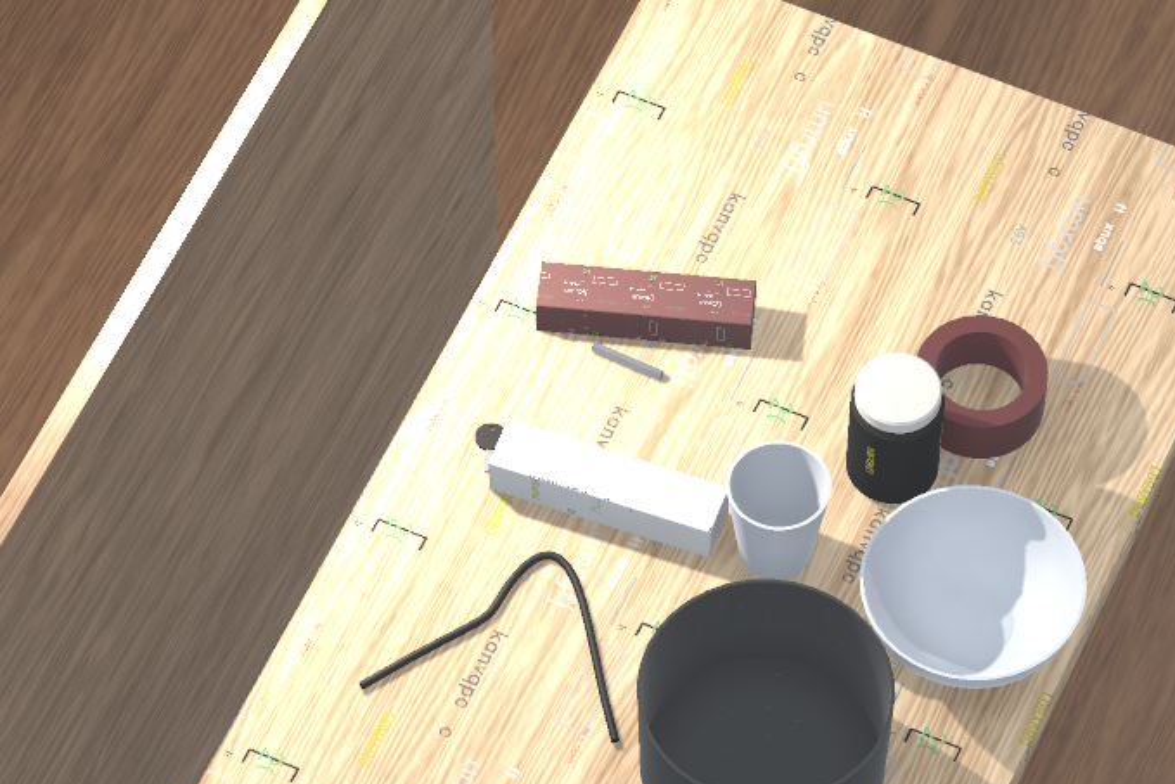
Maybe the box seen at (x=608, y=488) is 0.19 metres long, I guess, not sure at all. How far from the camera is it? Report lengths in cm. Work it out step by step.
Real size ~ 19.4 cm
Endpoints: (494, 452), (721, 523)
Size in pixels = sqrt((721 - 494)**2 + (523 - 452)**2) = 238 px
Focal length ~ 5870 px
Distance from the camera = focal length * real size / size in pixels = 5870 * 19.4 / 238 = 478.5 cm
